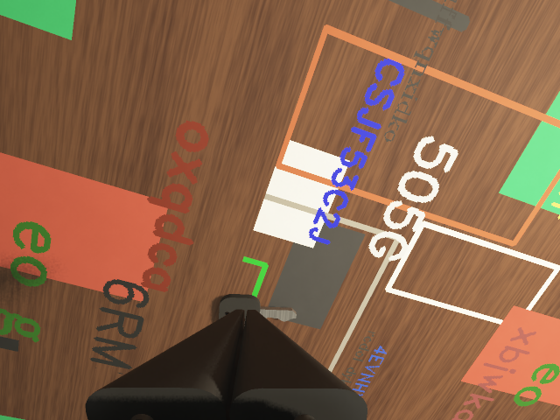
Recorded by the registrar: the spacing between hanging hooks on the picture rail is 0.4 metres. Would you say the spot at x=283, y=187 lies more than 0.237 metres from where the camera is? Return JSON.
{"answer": false}
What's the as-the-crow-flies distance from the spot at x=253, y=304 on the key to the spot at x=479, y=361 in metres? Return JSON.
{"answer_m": 0.169}
